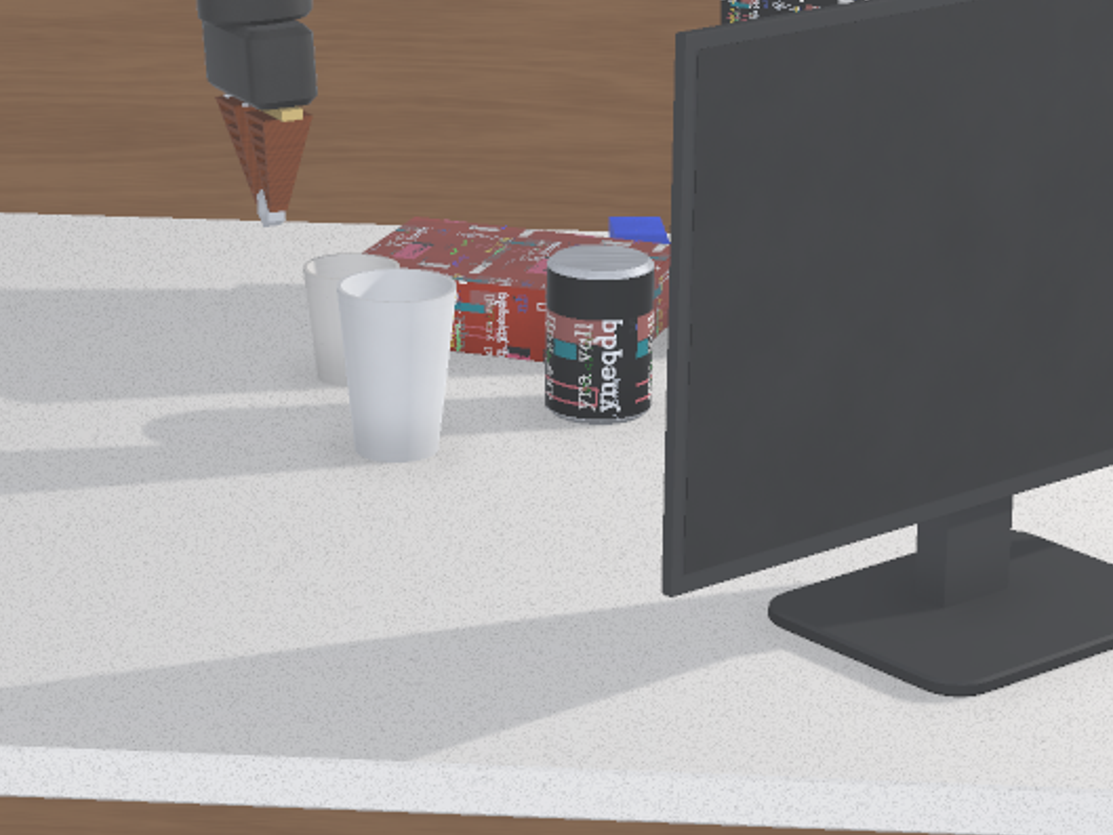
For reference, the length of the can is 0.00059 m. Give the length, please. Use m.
0.00059 m can't be right. It looks like about 0.12 m.
